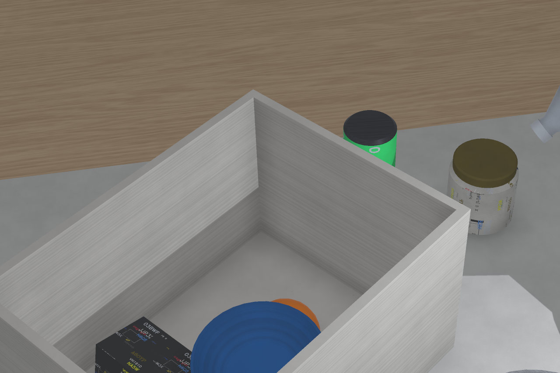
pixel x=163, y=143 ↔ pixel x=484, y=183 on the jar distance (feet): 5.3
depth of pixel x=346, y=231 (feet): 4.3
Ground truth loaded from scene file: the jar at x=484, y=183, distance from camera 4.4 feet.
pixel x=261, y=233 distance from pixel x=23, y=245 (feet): 1
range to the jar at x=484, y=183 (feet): 4.4
